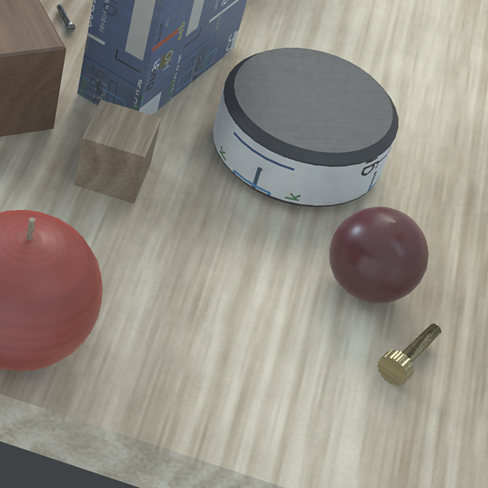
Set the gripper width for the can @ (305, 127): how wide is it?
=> 8.3cm
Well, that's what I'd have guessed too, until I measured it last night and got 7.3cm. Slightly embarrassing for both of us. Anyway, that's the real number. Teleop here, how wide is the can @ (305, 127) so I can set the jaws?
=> 7.3cm
